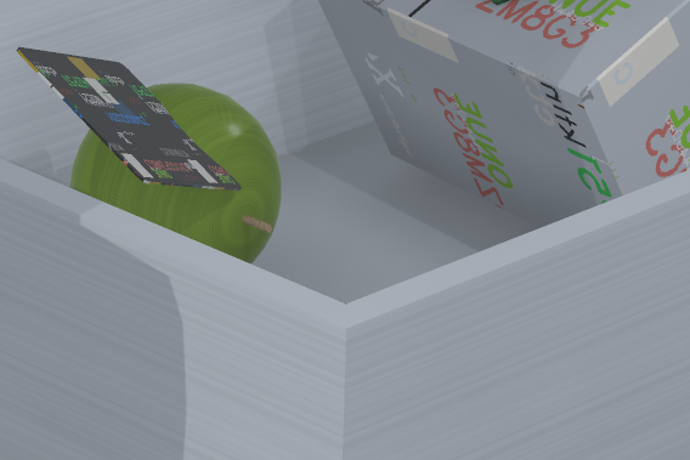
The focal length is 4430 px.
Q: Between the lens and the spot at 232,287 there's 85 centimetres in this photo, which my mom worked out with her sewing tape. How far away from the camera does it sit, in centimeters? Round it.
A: 85 centimetres
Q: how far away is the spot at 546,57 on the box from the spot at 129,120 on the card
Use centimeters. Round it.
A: approx. 10 centimetres
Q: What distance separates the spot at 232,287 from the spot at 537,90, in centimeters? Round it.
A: approx. 21 centimetres
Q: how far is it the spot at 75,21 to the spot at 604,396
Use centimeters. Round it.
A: approx. 24 centimetres
